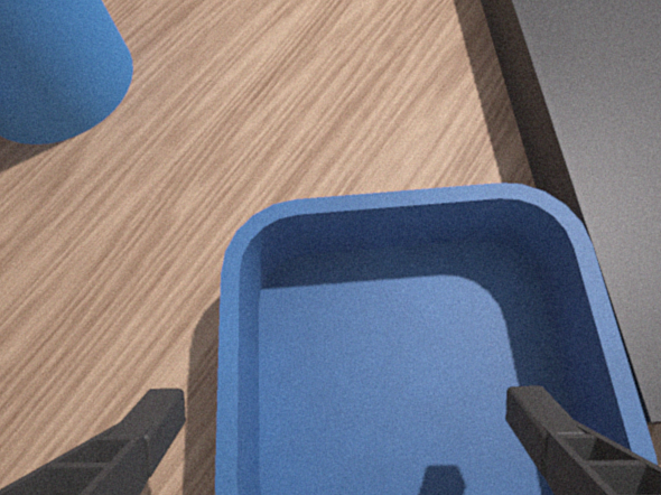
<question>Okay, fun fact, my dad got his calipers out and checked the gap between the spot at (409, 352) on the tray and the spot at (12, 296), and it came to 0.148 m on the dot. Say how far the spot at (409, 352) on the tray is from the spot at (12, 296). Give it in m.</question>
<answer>0.148 m.</answer>
